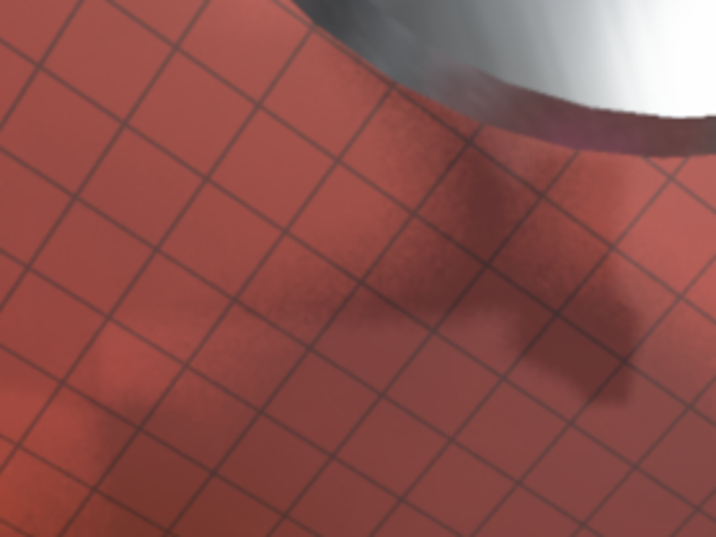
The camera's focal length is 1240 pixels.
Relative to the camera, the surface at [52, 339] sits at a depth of 21.1 cm.
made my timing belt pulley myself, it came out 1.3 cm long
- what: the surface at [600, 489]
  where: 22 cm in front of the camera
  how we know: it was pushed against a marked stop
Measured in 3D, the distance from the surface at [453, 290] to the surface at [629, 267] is 3 cm.
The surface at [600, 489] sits 22 cm from the camera.
